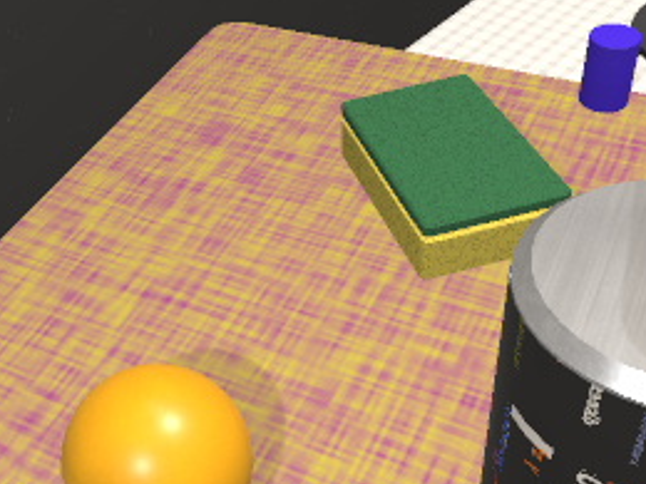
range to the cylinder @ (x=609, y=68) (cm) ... 45.7
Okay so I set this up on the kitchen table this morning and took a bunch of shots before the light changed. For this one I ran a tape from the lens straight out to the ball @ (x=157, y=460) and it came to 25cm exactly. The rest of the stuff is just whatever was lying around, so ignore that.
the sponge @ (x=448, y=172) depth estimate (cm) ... 37
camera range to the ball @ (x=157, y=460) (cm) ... 25
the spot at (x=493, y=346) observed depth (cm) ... 34.3
